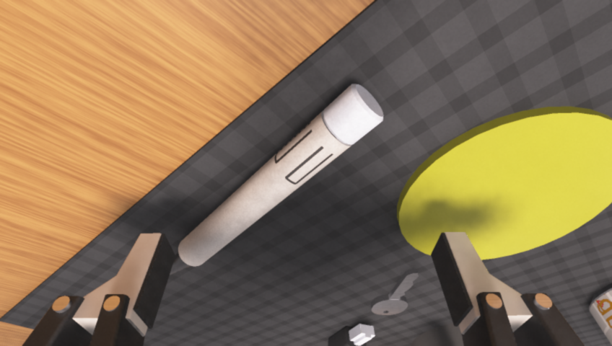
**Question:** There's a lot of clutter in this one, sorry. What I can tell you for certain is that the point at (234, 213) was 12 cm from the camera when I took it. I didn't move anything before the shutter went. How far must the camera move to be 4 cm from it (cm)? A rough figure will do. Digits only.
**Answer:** 8

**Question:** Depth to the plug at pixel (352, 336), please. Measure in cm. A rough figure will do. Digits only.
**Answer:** 22

